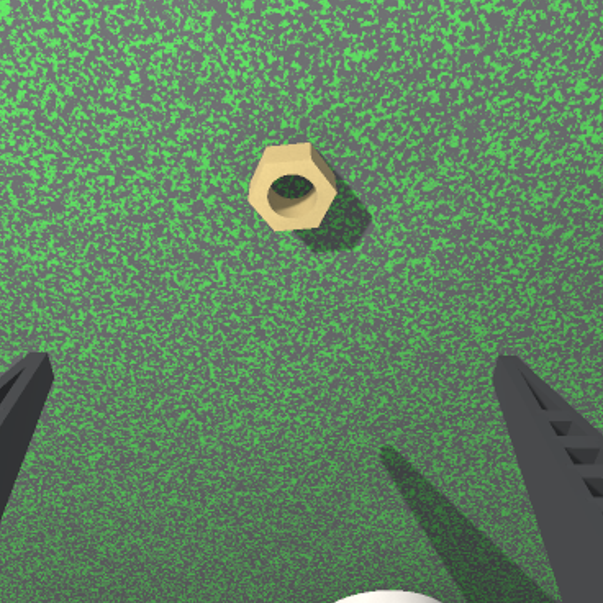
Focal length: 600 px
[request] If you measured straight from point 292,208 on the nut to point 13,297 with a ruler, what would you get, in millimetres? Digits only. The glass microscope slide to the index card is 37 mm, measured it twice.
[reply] 120
